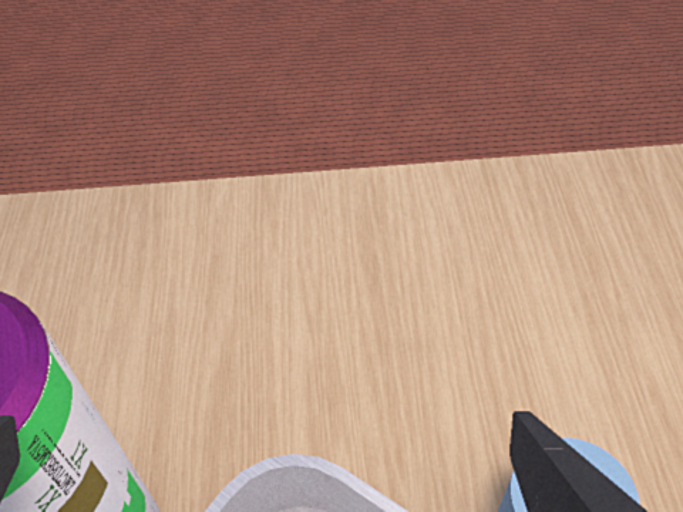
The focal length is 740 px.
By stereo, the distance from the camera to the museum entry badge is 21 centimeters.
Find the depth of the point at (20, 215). 37.4 centimeters
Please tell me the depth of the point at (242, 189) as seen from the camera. 38.1 centimeters
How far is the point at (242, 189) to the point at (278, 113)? 105.5 centimeters
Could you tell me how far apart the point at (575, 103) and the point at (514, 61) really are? 16 centimeters
